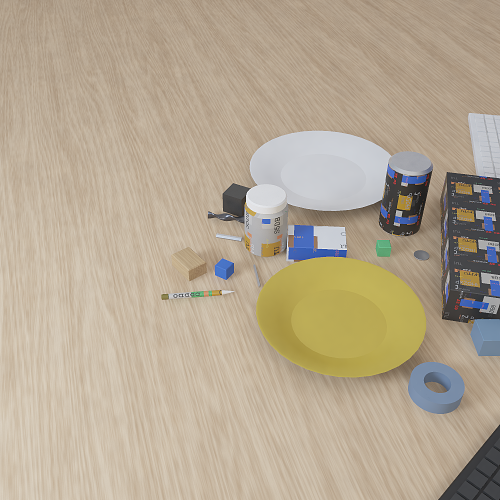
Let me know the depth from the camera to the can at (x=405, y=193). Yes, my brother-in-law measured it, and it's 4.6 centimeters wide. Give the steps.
True size ≈ 4.6 cm (your figure)
Edges: (384, 190), (426, 198)
Apparent size = sqrt((426 - 384)^2 + (198 - 190)^2) = 43 px
Focal length ≈ 630 px
Depth = focal length * true size / apparent size = 630 * 4.6 / 43 = 67.4 cm
